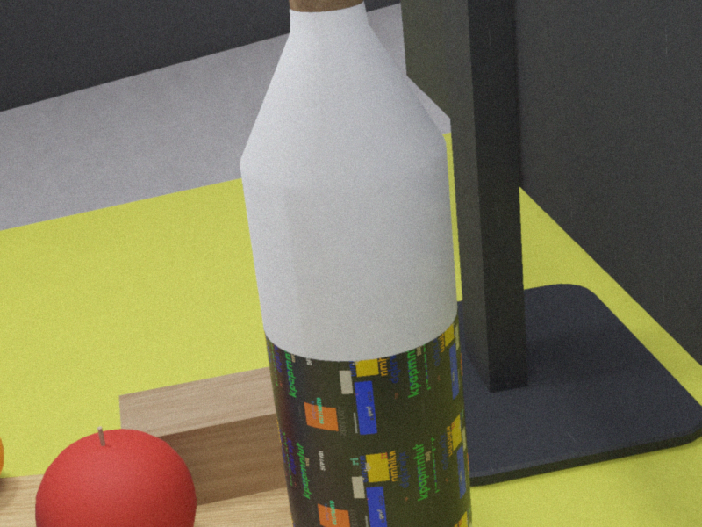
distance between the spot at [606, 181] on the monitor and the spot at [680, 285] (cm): 8
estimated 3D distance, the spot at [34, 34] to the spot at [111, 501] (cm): 357
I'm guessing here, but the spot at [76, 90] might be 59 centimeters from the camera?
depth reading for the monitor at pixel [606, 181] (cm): 55
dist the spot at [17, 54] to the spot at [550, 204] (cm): 353
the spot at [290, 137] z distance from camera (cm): 46
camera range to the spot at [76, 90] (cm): 405
